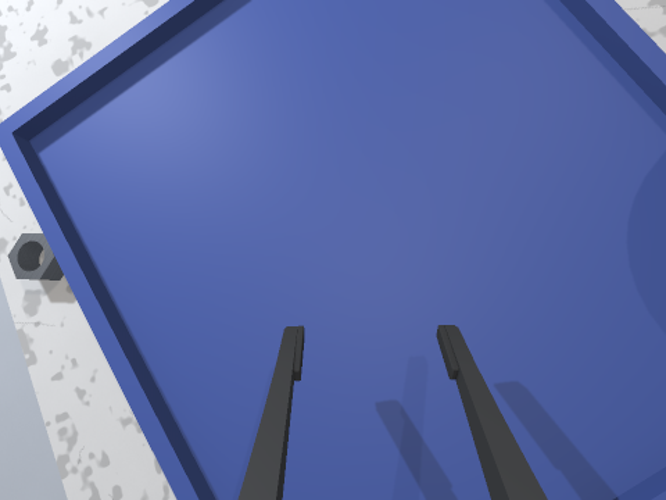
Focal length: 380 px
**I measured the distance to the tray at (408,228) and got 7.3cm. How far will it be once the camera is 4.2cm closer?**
3.1cm

